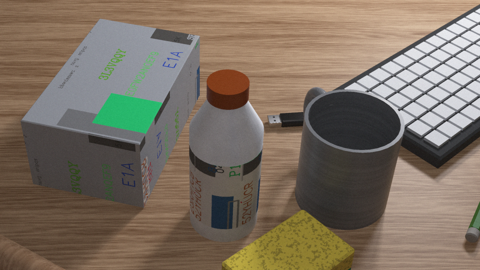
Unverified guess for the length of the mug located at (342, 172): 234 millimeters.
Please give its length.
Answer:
roughly 114 millimeters
